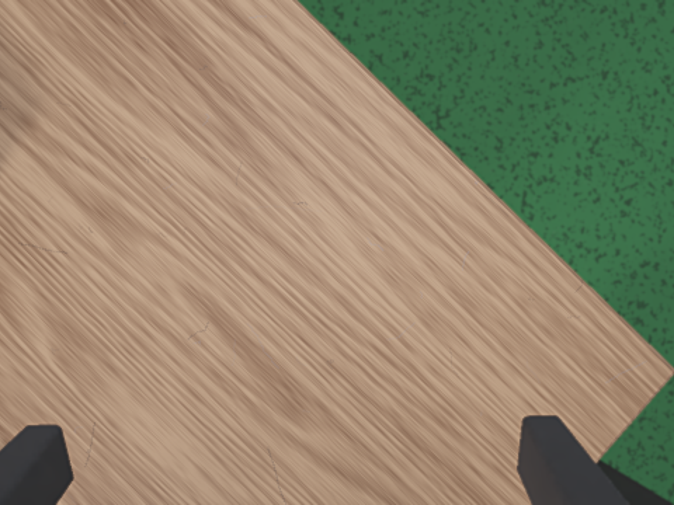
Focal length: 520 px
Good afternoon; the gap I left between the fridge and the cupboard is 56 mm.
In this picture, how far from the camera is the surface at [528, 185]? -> 1062 mm.
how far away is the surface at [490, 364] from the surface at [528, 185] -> 961 mm.
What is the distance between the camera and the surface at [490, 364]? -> 179 mm.
